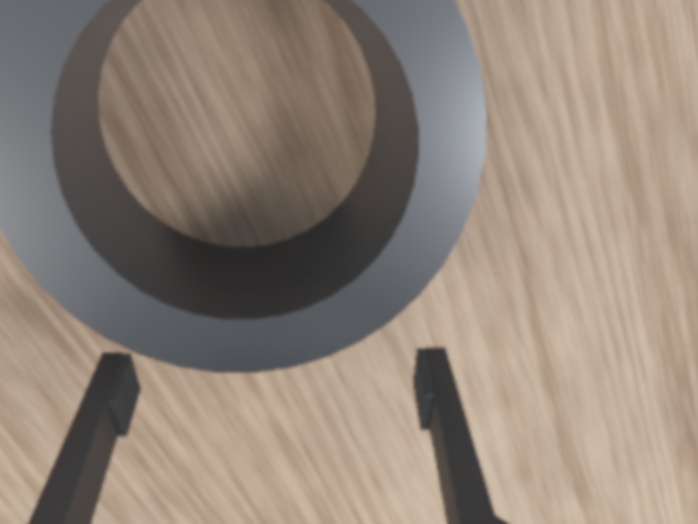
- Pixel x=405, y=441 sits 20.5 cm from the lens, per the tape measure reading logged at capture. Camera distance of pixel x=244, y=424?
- about 19.2 cm
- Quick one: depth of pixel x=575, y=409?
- about 21.1 cm
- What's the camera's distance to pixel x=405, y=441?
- 20.5 cm
